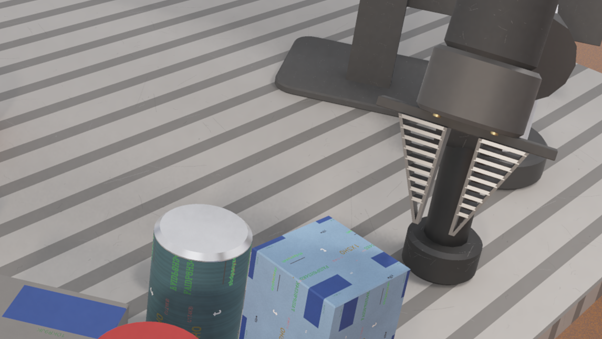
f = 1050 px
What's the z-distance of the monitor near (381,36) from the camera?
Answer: 1.258 m
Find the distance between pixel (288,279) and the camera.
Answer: 0.603 m
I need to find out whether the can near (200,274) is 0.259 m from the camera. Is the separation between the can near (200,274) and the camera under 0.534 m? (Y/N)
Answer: N
